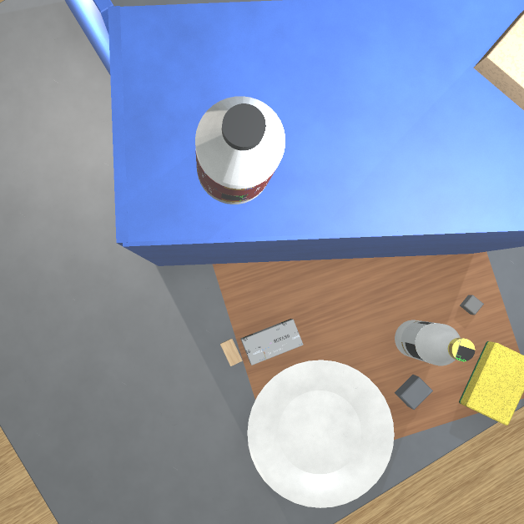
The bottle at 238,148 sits 0.51 meters from the camera.
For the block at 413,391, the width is 0.04 meters.
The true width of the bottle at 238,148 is 0.07 meters.
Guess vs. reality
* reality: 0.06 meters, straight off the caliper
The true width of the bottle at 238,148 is 0.06 meters.
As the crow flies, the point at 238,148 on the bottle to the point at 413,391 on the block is 0.69 meters.
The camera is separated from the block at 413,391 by 1.05 meters.
